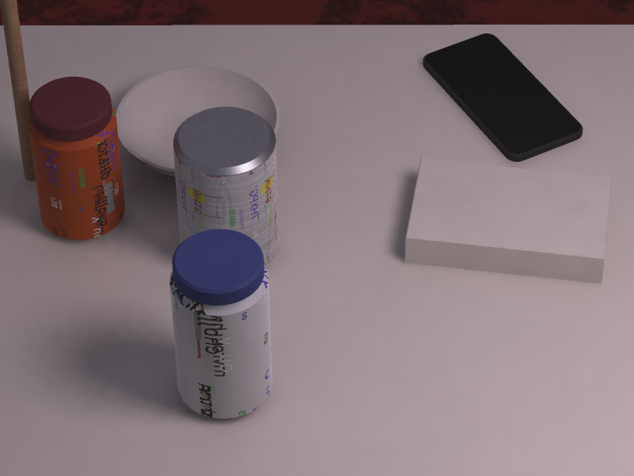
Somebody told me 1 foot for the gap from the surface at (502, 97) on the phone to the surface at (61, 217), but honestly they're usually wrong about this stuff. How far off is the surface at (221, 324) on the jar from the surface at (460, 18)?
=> 5.2 feet
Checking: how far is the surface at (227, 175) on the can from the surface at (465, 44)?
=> 1.1 feet
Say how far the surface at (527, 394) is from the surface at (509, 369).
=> 0.1 feet
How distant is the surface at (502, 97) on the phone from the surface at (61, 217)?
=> 1.2 feet
